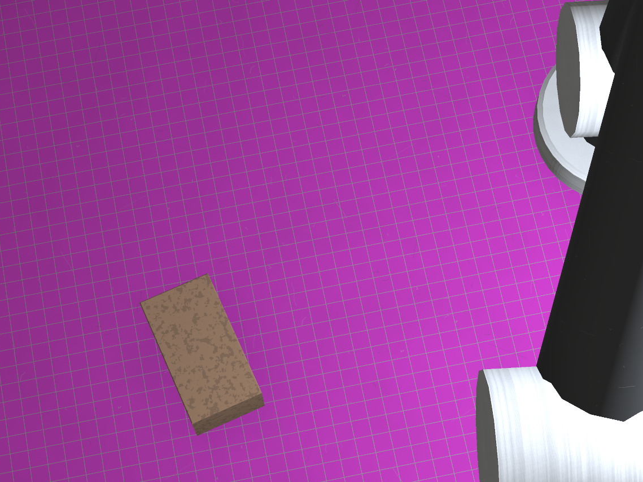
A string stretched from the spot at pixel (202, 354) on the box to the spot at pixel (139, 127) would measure 22cm.
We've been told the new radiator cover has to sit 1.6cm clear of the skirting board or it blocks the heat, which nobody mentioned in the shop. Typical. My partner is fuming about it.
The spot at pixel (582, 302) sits 75cm from the camera.
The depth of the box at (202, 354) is 109cm.
